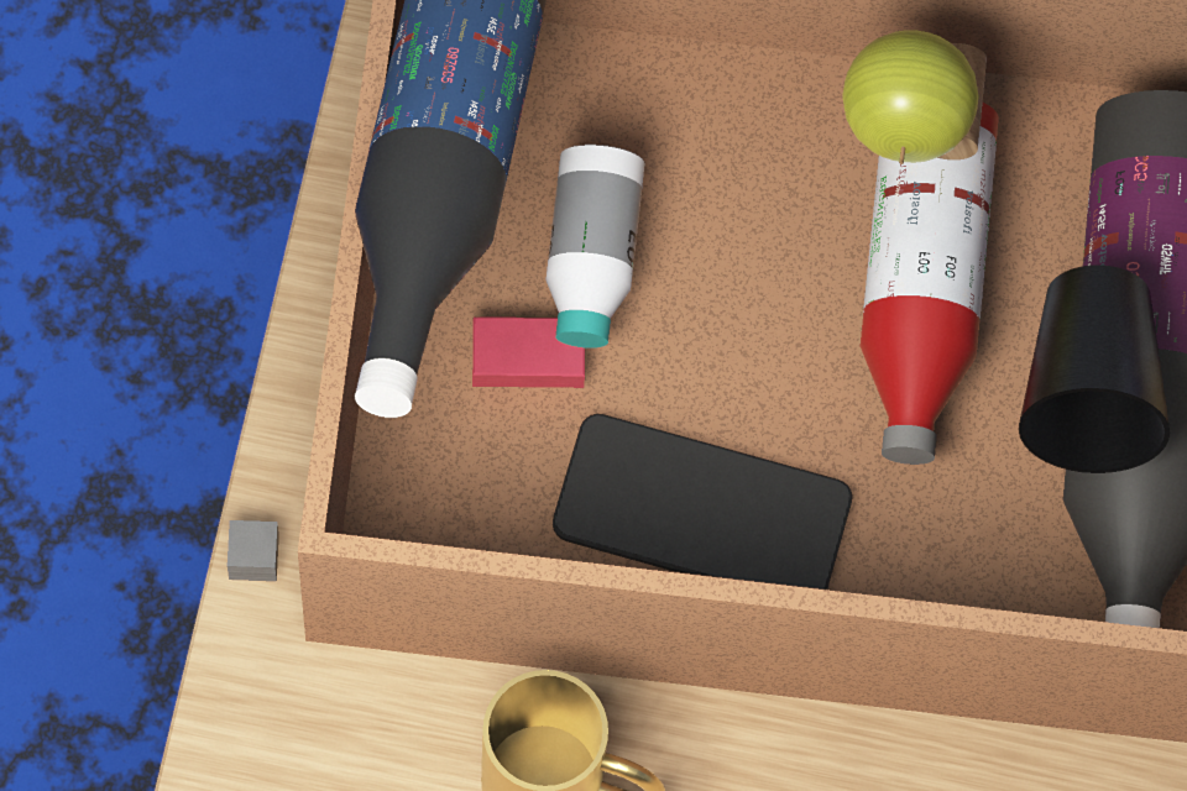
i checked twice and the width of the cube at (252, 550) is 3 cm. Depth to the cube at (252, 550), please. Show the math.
Actual size ~ 3.0 cm, as given
Opposite edges: (227, 549), (277, 552)
Size in pixels = sqrt((277 - 227)**2 + (552 - 549)**2) = 50 px
Focal length ~ 5110 px
Distance from the camera = focal length * actual size / size in pixels = 5110 * 3.0 / 50 = 306.6 cm
